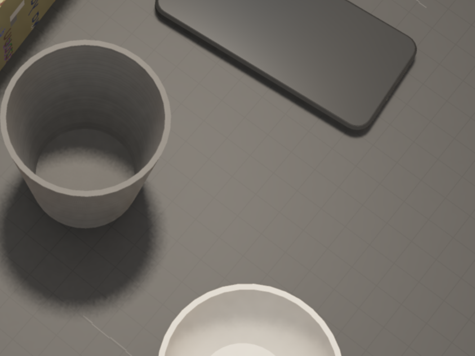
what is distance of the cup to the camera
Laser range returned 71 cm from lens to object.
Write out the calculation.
Distance from the camera: about 71.0 cm (as stated)
Answer: 71.0 cm
